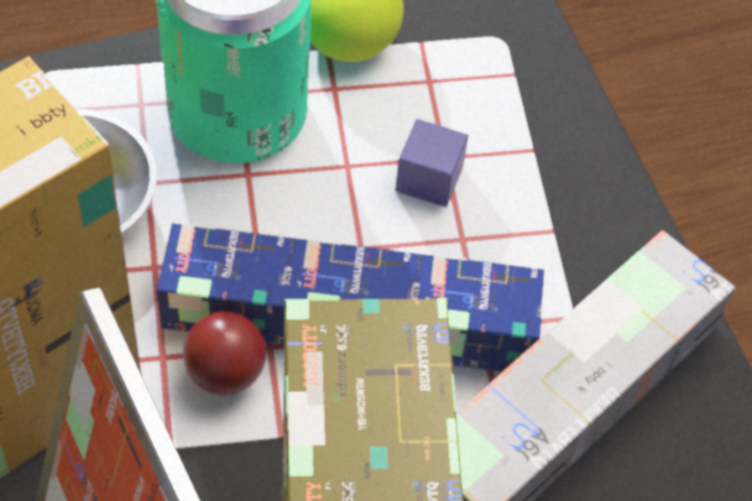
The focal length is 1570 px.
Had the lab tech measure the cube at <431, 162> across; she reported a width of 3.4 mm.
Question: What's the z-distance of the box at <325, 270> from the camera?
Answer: About 81.4 cm.

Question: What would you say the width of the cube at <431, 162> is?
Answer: 3.4 mm can't be right. It looks like about 3.4 cm.

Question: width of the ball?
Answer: Roughly 4.1 cm.

